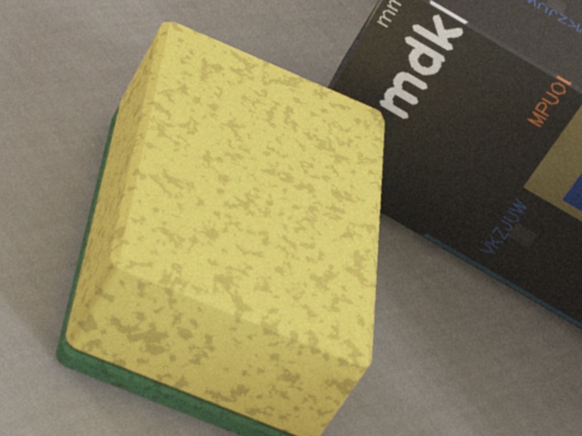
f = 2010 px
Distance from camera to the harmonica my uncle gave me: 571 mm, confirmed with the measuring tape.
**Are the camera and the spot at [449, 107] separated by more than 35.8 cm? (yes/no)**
Yes.

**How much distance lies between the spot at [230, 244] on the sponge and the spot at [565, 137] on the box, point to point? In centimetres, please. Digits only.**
12.1

